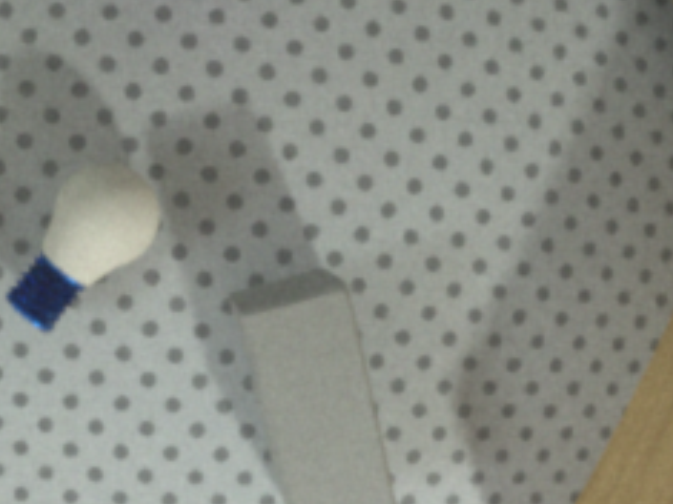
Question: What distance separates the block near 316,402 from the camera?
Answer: I'd estimate 0.232 m.

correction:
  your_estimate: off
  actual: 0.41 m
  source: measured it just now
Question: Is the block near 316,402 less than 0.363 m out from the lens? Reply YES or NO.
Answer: NO

